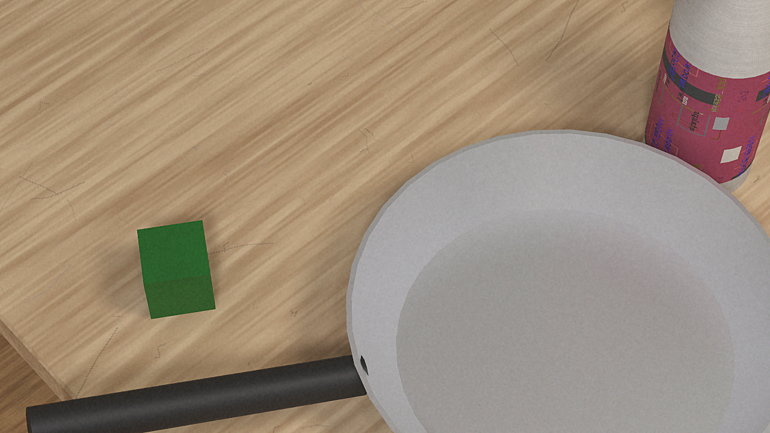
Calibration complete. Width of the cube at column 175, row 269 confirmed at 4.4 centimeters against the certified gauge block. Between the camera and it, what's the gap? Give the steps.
True size ≈ 4.4 cm (given)
Edges: (142, 274), (209, 264)
Apparent size = √((209 − 142)² + (274 − 264)²) = 68 px
Focal length ≈ 1590 px
Depth = focal length × true size / apparent size = 1590 × 4.4 / 68 = 102.9 cm
